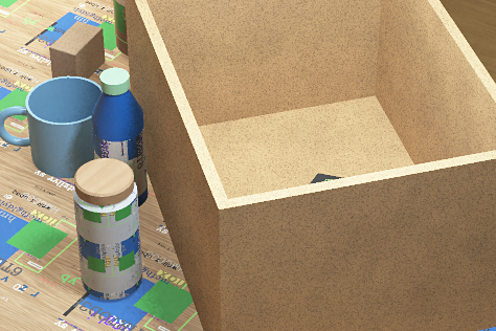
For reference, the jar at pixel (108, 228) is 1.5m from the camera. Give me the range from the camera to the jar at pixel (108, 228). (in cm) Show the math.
Depth ≈ 150.0 cm (as stated)
There's nothing to calculate: the depth is 150.0 cm.
